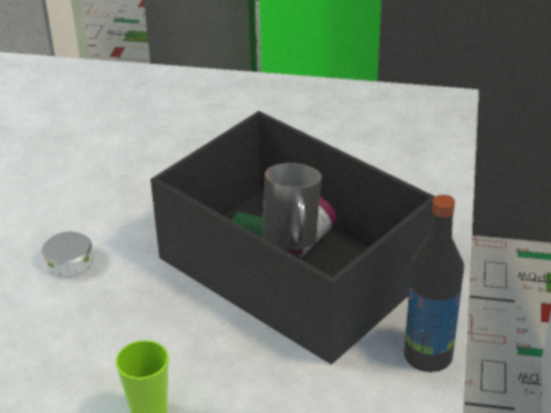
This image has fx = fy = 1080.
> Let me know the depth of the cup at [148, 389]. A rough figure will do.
1.5 m
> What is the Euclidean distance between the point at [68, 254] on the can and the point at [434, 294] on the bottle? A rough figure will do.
0.6 m
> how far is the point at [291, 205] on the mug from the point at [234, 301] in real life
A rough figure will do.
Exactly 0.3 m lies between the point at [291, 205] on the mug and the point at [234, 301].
0.3 m
